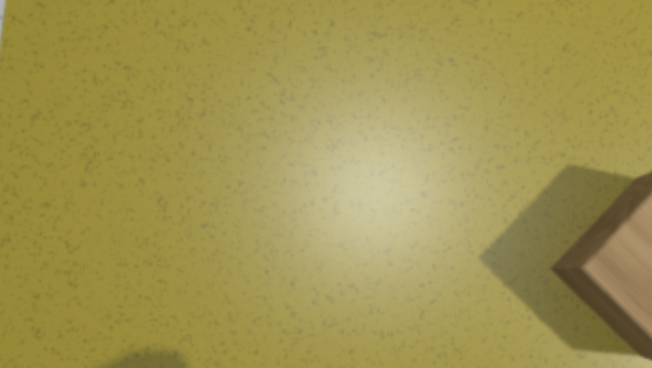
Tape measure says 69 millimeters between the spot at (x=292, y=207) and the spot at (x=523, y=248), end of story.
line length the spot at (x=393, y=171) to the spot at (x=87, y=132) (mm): 87
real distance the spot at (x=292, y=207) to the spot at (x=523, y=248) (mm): 69
